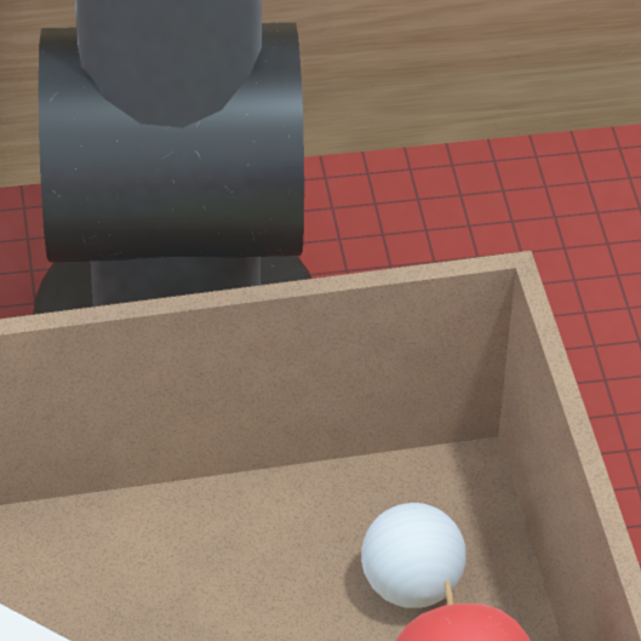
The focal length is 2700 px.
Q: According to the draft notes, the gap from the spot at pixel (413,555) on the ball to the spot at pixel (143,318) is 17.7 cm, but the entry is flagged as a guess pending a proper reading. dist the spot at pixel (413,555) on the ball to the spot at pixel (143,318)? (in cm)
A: 15.8 cm
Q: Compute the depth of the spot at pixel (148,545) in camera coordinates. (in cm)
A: 124.2 cm
